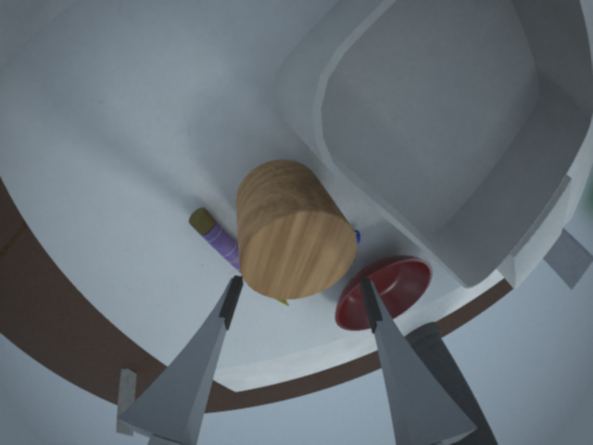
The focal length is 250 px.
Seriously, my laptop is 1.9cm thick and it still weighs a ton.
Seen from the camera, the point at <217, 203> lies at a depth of 14cm.
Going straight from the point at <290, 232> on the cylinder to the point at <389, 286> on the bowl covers 18cm.
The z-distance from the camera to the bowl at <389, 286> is 24cm.
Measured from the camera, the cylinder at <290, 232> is 10cm away.
